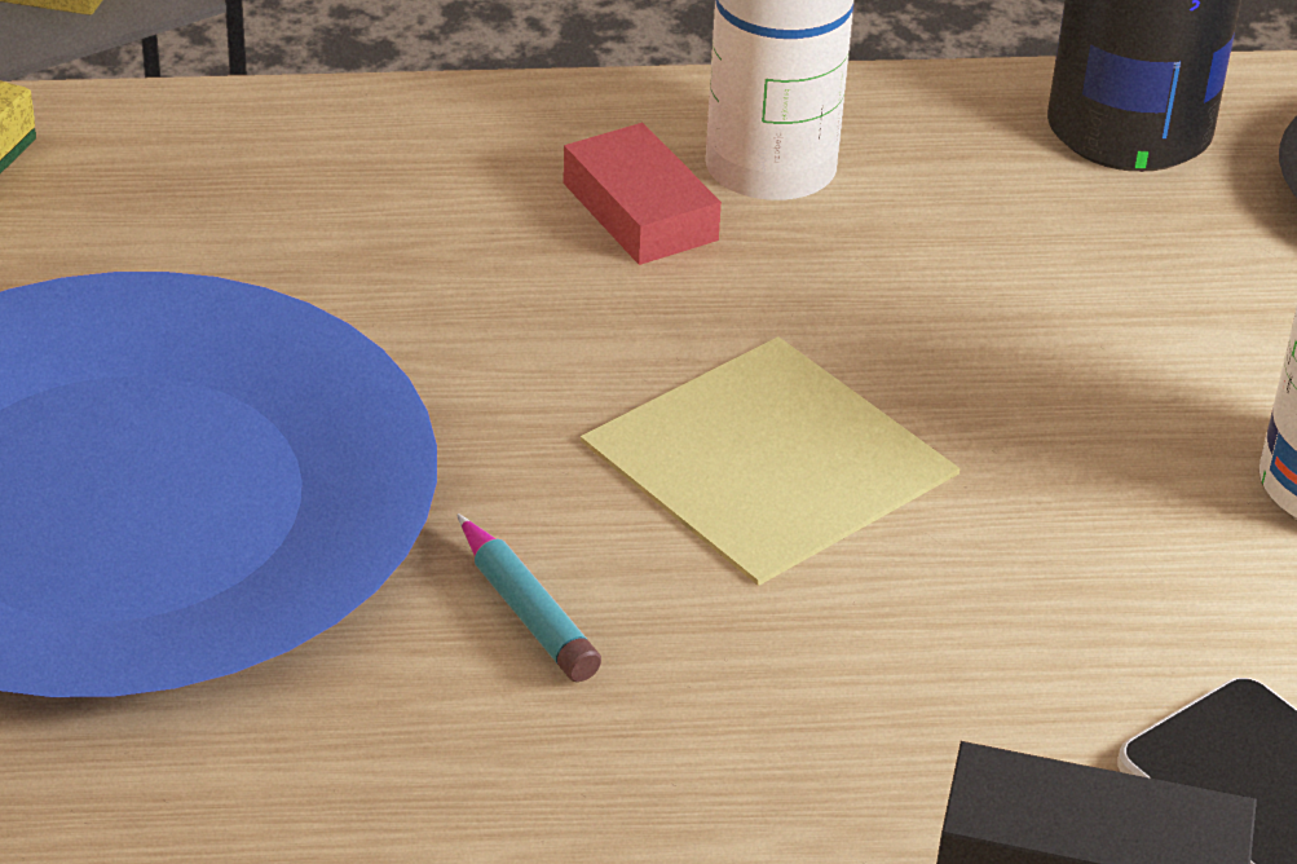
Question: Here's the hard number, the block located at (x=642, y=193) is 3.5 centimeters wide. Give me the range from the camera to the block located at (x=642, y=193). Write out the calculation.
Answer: Actual size = 3.5 cm (from the question)
Endpoints: (605, 227), (677, 158)
Apparent size = √((677 - 605)² + (227 - 158)²) = 100 px
Focal length ≈ 2830 px
Depth = focal length · actual size / apparent size = 2830 · 3.5 / 100 = 99.0 cm
